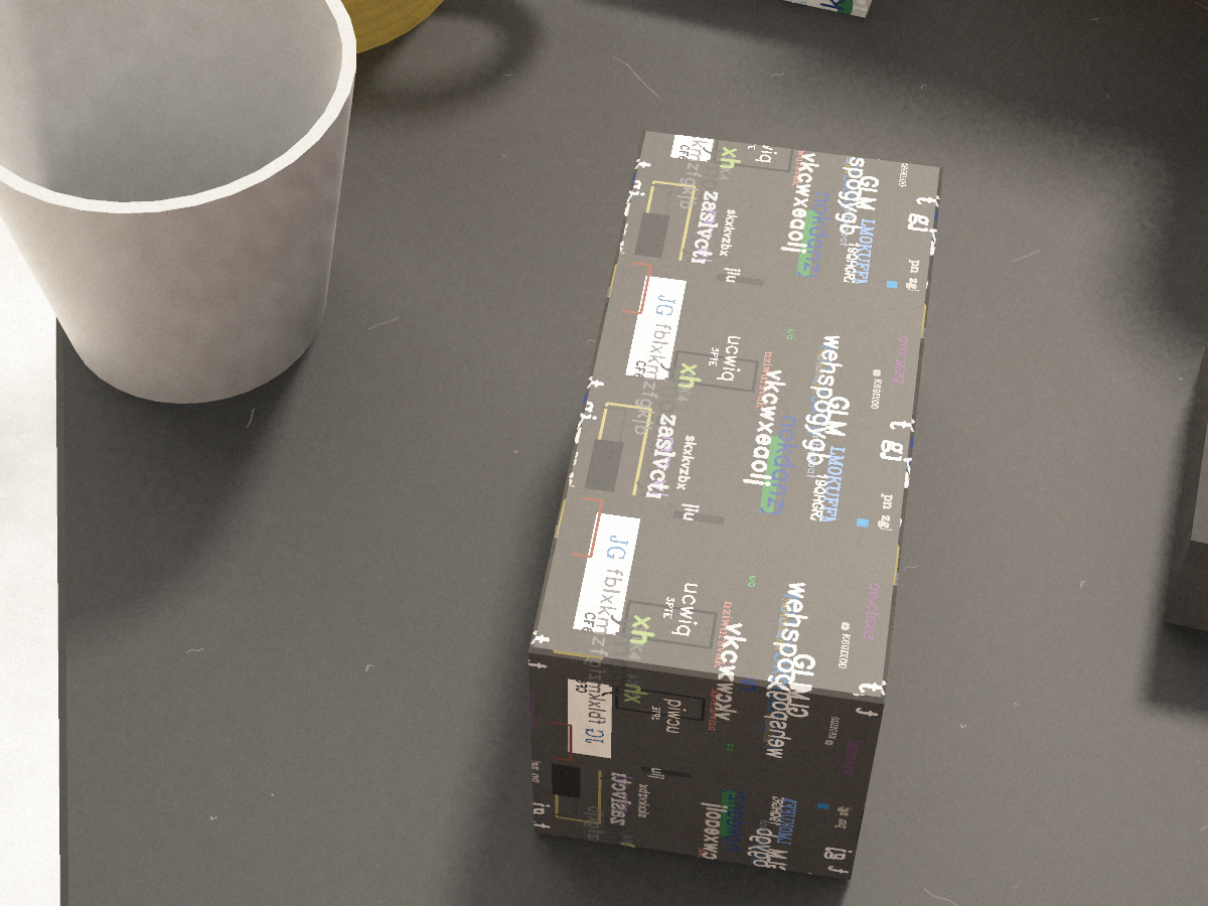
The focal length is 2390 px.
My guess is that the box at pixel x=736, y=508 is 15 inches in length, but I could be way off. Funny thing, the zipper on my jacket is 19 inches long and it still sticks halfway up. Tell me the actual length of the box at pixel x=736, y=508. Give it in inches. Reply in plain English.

The true length of the box at pixel x=736, y=508, not its pixel size, is 6 inches.

